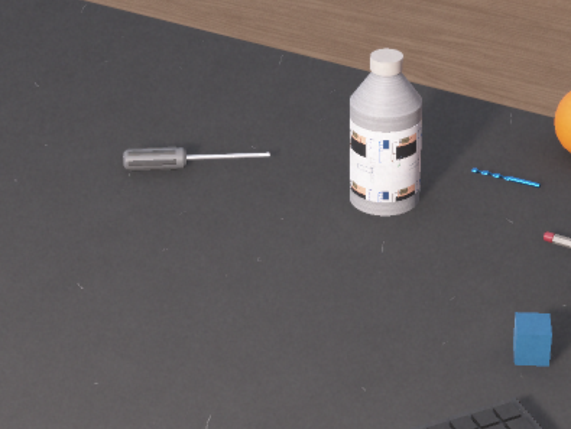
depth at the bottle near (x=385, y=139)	134.7 cm
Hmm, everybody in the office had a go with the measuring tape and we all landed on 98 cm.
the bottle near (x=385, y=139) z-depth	98 cm
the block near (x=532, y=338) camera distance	85.6 cm
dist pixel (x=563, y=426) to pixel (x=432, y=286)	15.3 cm
